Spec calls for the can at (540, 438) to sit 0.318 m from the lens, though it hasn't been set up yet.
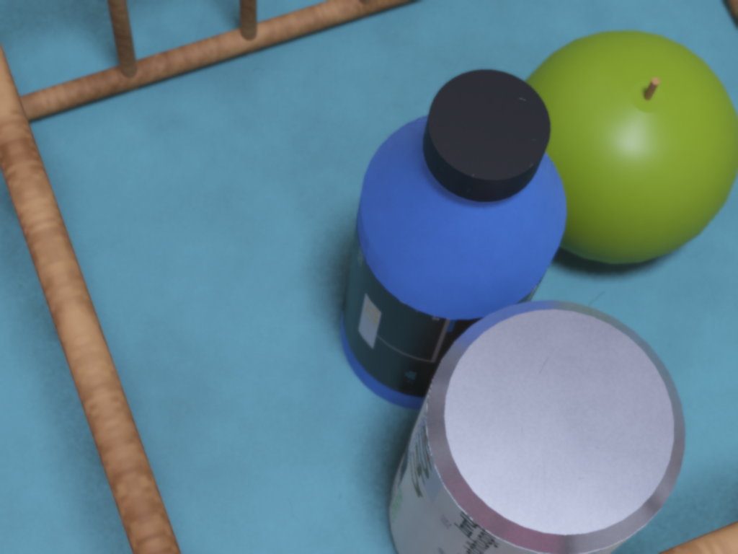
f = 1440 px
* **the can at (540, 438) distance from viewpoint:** 0.358 m
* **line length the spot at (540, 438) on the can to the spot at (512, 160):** 0.069 m
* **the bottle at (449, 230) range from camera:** 0.368 m
